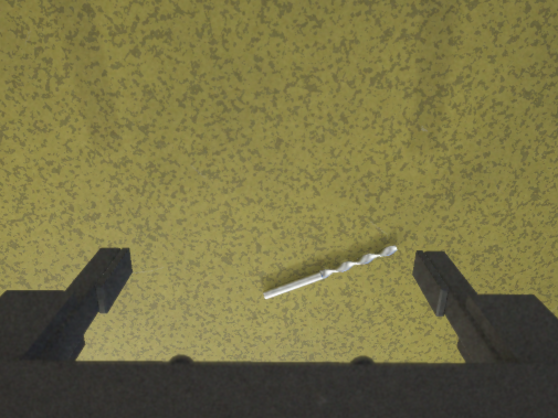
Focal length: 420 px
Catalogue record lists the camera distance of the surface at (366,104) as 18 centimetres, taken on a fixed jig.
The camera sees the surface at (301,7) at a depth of 16.5 centimetres.
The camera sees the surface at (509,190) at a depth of 19.6 centimetres.
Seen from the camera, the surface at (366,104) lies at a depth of 18 centimetres.
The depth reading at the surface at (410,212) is 20 centimetres.
